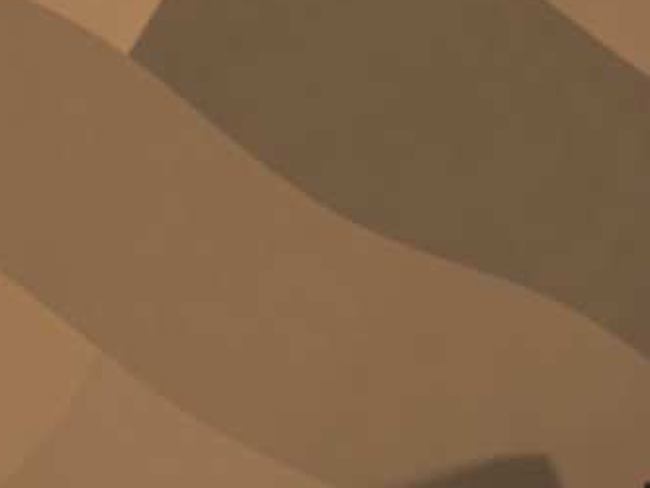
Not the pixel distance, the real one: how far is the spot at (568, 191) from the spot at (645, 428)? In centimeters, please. 2.6
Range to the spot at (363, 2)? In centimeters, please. 15.6
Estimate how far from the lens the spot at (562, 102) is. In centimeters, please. 15.9
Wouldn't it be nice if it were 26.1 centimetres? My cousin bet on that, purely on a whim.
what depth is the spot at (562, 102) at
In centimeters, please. 15.9
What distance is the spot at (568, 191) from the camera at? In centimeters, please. 15.8
